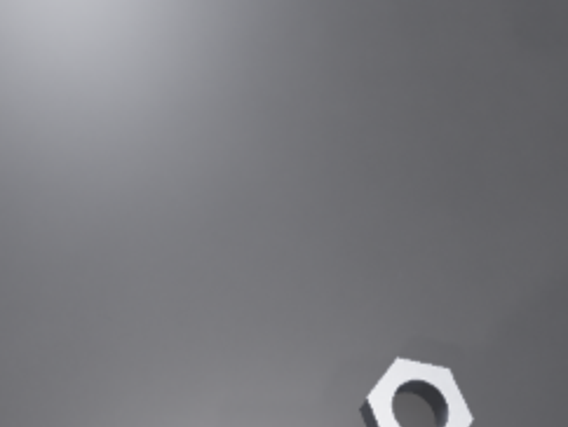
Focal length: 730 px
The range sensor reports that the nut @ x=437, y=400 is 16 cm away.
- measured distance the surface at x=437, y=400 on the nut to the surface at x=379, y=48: 10 cm
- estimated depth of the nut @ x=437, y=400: 16 cm
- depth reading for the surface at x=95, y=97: 20 cm
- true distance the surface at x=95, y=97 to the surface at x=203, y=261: 6 cm
